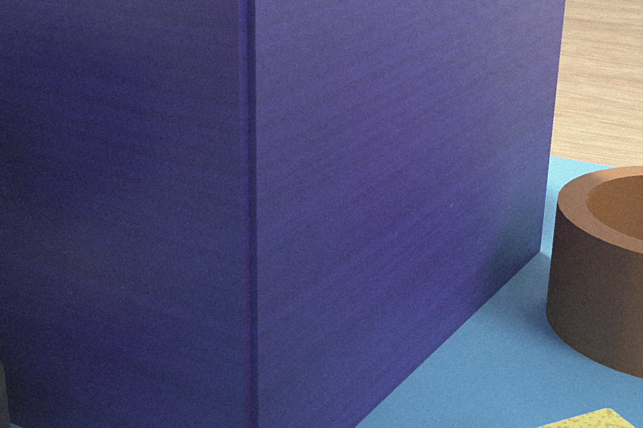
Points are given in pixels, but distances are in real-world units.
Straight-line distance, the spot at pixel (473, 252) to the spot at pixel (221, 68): 18.3 centimeters.
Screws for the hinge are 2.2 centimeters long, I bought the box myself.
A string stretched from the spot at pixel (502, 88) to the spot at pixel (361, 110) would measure 11 centimeters.
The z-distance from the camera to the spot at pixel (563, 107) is 308.8 centimeters.
